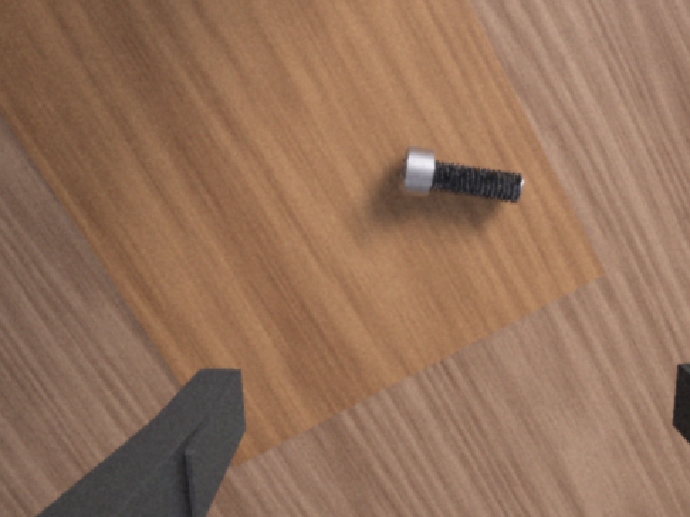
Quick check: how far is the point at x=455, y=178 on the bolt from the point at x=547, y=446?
6.5 inches
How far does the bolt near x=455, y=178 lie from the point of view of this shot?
11.1 inches
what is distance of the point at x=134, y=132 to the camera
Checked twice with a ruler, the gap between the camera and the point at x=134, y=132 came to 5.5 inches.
5.5 inches
